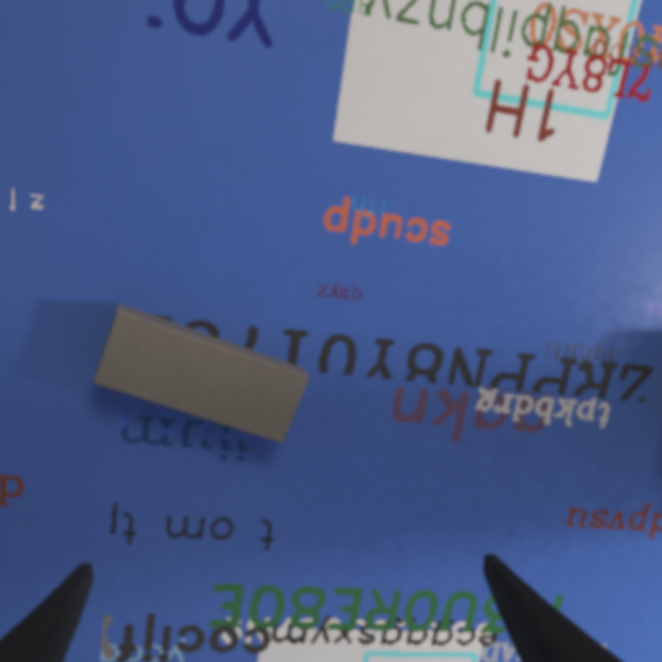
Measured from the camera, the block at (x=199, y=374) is 0.347 m away.
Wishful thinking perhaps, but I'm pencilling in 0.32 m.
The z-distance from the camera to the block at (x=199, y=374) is 0.347 m.
